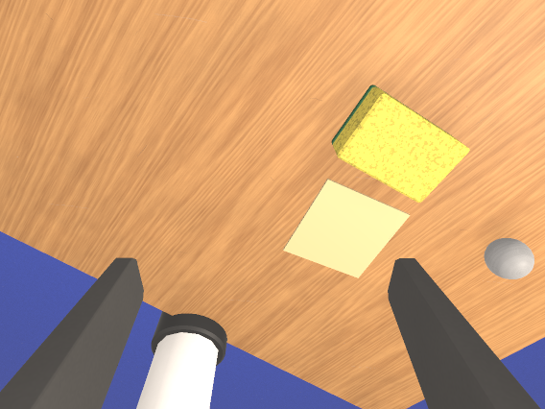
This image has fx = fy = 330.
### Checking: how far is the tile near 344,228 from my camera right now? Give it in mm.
324 mm.

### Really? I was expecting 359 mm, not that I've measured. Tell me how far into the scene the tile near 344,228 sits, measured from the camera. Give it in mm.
324 mm.

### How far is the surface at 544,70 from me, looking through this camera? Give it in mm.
247 mm.

